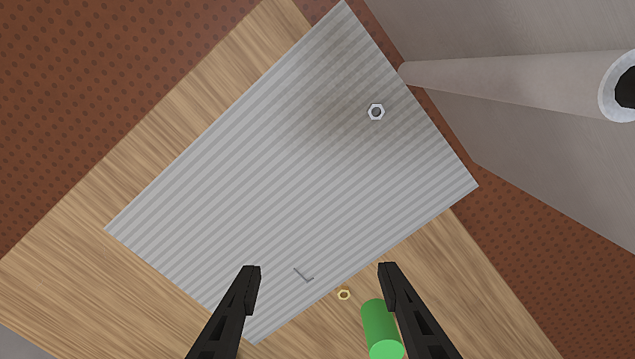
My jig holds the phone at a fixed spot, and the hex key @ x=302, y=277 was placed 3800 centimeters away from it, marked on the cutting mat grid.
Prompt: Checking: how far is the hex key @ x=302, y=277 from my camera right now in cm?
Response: About 47.5 centimeters, going by the photo. Is 3800 centimeters a typo?

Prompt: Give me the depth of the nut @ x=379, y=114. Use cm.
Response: Approximately 38.7 centimeters

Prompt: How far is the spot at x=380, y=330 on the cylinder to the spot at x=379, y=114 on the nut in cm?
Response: Approximately 30.4 centimeters

